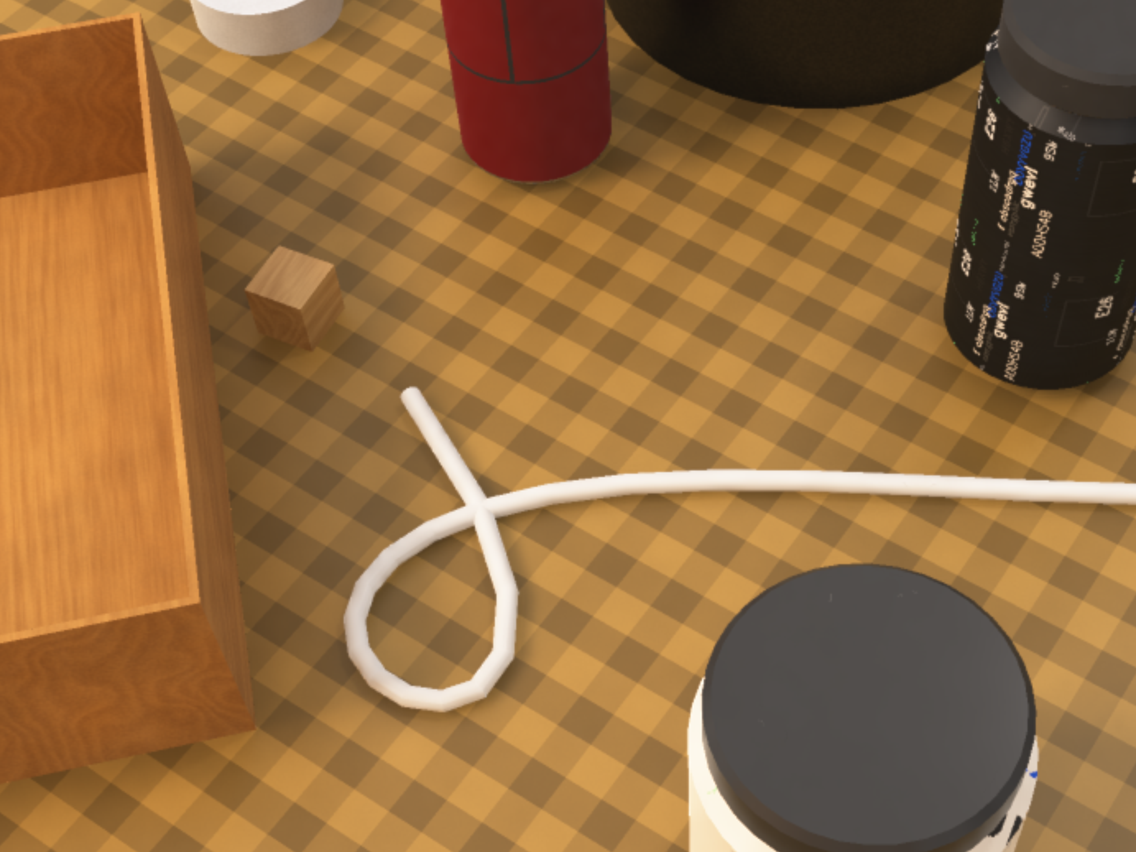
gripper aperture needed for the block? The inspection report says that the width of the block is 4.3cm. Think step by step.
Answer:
Real span: about 4.3 cm (from the question)
No estimate is needed, so the answer is 4.3 cm.
